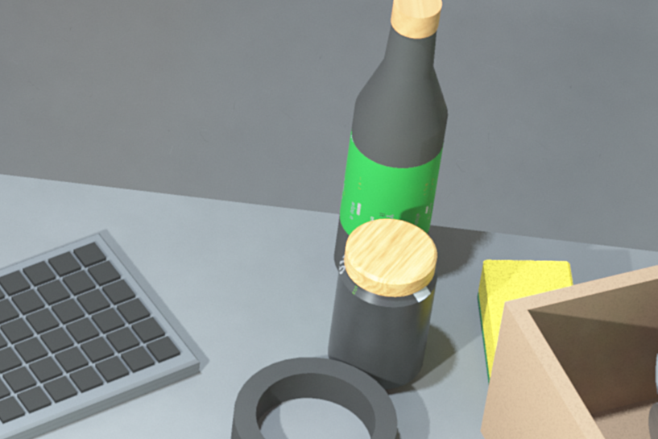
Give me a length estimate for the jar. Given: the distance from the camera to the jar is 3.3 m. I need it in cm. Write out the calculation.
Depth ~ 330.0 cm (as stated)
Endpoints: (370, 376), (397, 220)
Size in pixels = sqrt((397 - 370)**2 + (376 - 220)**2) = 158 px
Focal length ~ 3860 px
Real size = depth * size in pixels / focal length = 330.0 * 158 / 3860 = 13.5 cm
